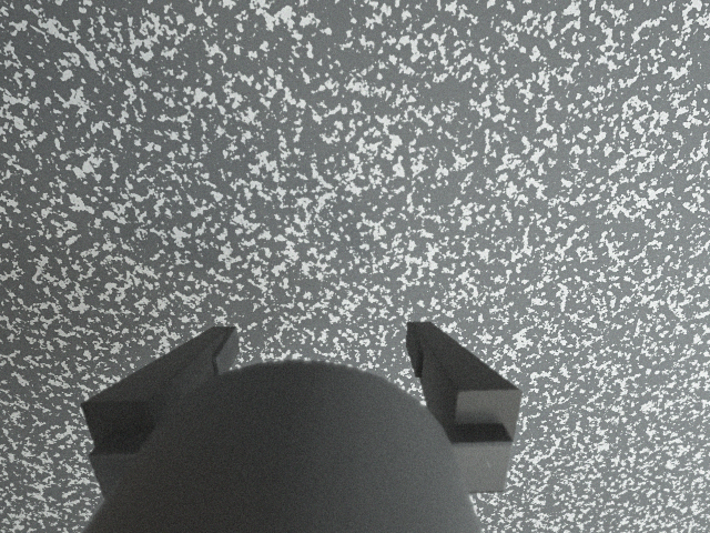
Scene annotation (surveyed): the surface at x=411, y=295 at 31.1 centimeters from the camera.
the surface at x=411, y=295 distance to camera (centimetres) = 31.1
